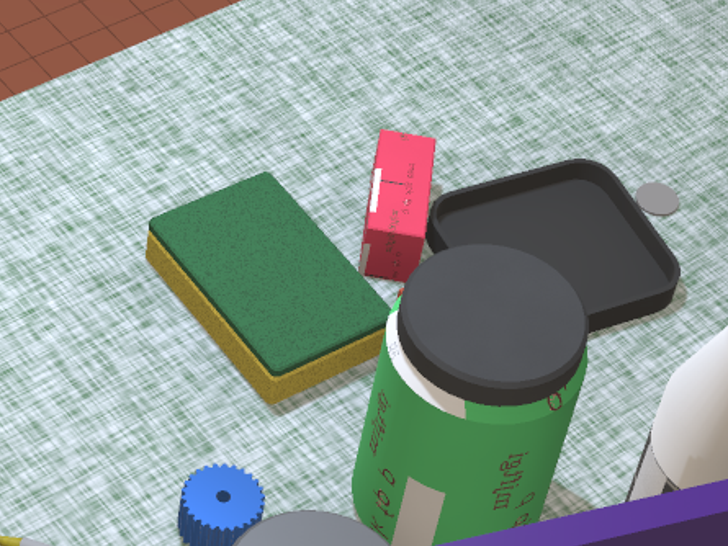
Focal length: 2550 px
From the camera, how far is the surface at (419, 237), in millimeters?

1164 millimetres

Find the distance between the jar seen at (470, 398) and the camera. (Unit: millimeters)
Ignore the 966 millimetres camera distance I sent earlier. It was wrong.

995 millimetres

